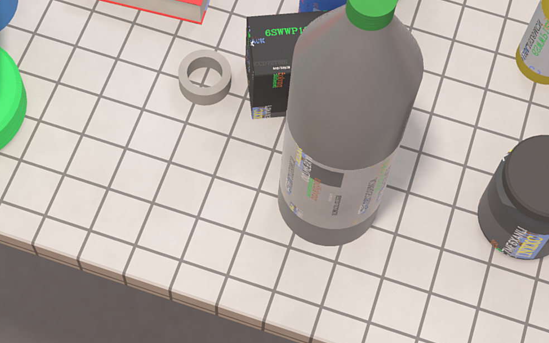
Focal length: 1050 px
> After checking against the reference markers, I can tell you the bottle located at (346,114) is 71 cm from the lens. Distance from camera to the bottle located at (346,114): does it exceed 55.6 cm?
yep
